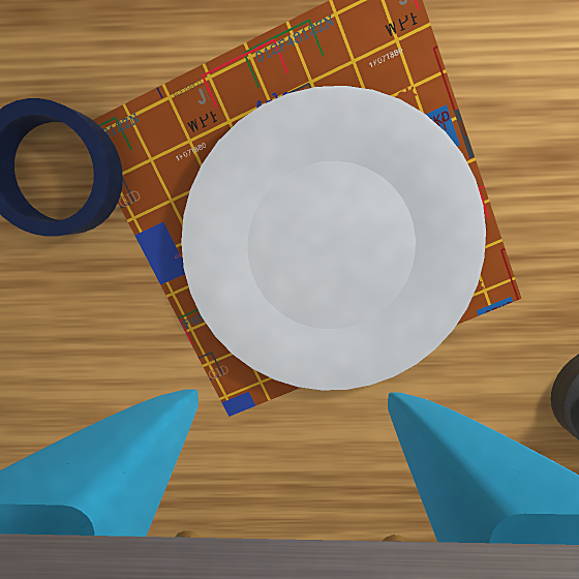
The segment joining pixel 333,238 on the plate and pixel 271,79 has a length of 12.9 cm.
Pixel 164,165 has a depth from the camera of 30.5 cm.
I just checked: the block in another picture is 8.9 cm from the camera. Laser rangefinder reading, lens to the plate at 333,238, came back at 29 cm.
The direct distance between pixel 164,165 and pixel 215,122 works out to 4.9 cm.
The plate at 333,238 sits 29 cm from the camera.
